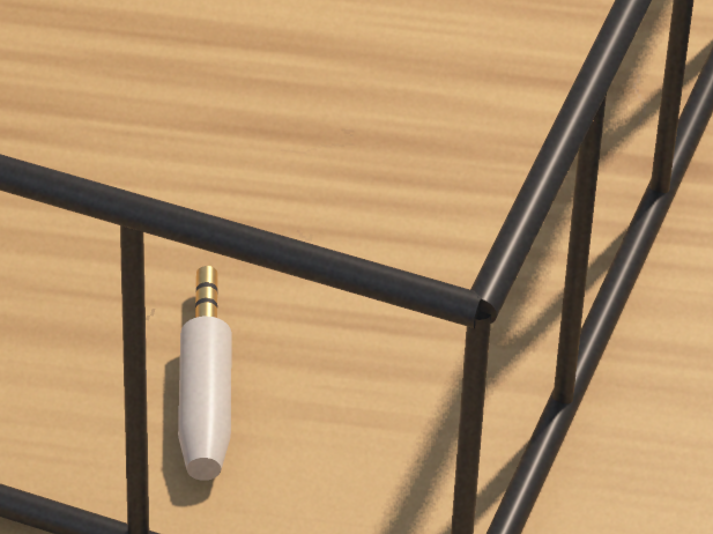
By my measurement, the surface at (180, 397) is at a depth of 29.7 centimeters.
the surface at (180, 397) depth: 29.7 centimeters
